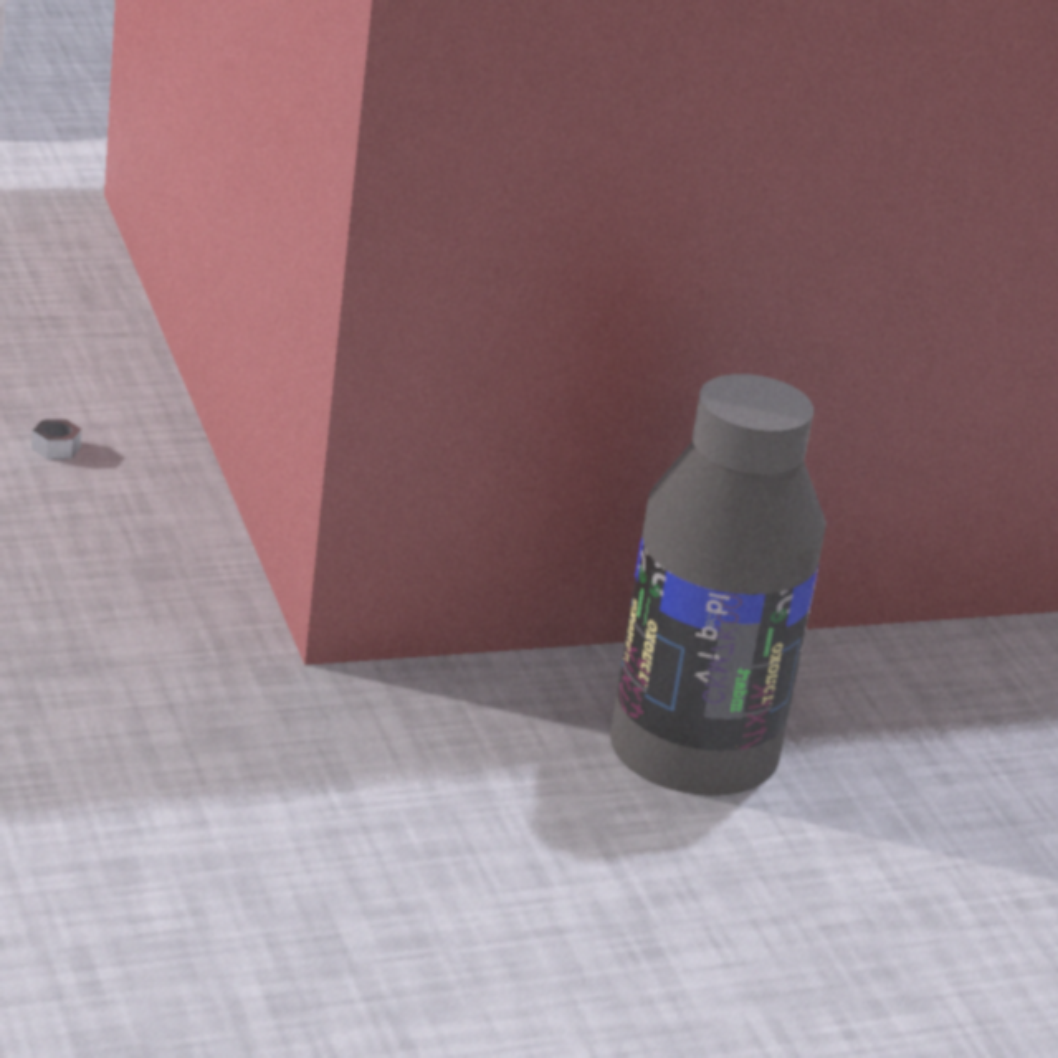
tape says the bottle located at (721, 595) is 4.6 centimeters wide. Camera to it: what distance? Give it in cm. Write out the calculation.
Physical span ~ 4.6 cm, as given
Opposite edges: (637, 569), (810, 599)
Span in the image = sqrt((810 - 637)**2 + (599 - 569)**2) = 176 px
Focal length ~ 3100 px
Distance = focal length * physical span / span in the image = 3100 * 4.6 / 176 = 81.0 cm
